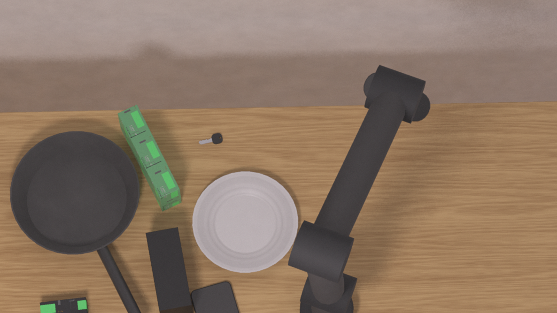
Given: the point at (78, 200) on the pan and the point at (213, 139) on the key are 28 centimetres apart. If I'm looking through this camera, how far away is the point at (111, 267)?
About 380 centimetres
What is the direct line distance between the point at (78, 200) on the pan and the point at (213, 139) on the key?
28 centimetres
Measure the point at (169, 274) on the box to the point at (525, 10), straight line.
About 88 centimetres
